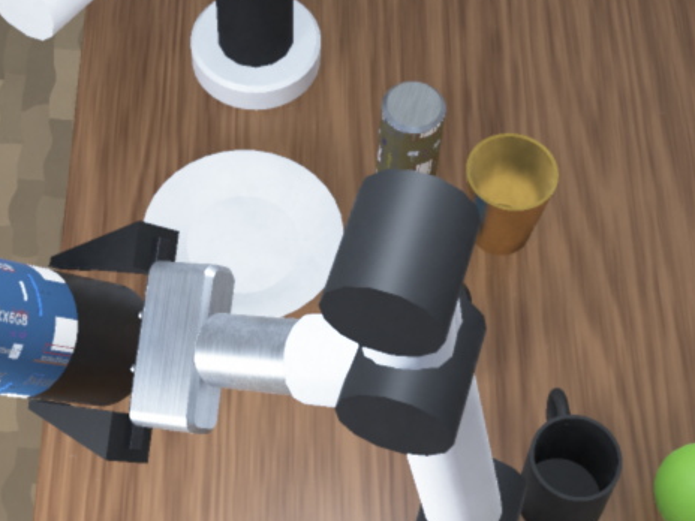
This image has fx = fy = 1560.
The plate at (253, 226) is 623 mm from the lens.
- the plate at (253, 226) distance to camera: 623 mm.
